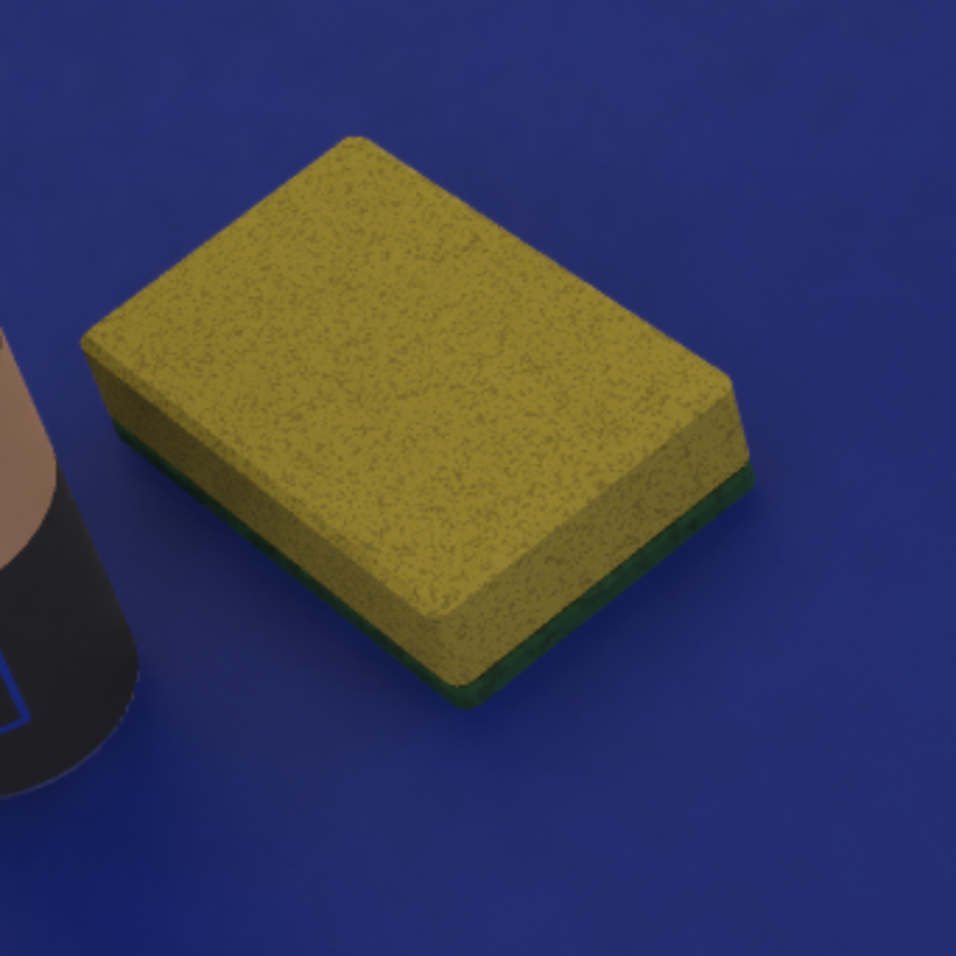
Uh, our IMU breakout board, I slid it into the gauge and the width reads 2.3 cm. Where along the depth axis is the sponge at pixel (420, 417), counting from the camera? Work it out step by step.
Real size ~ 7.8 cm
Opposite edges: (288, 573), (543, 254)
Size in the image = sqrt((543 - 288)**2 + (573 - 254)**2) = 408 px
Focal length ~ 3920 px
Depth = focal length * real size / size in the image = 3920 * 7.8 / 408 = 74.9 cm
